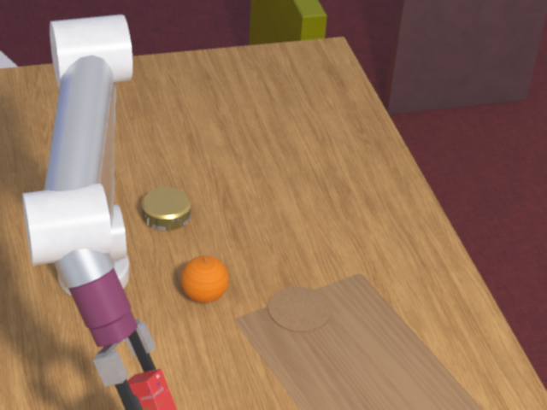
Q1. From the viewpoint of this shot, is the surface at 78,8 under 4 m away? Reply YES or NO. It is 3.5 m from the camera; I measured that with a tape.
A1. YES.

